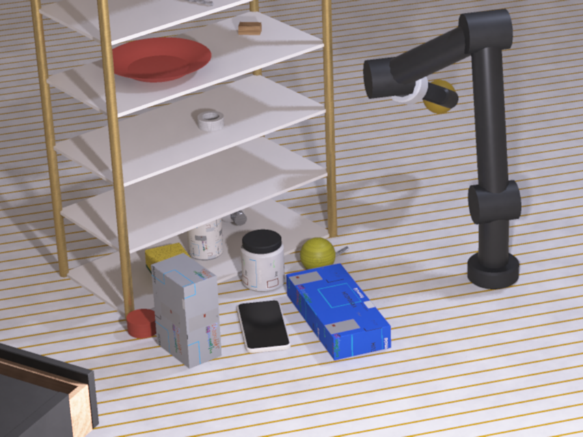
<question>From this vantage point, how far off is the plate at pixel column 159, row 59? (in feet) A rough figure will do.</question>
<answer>About 11 ft.</answer>
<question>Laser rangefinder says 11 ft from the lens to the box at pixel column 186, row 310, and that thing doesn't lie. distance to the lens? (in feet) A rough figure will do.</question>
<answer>11 ft.</answer>
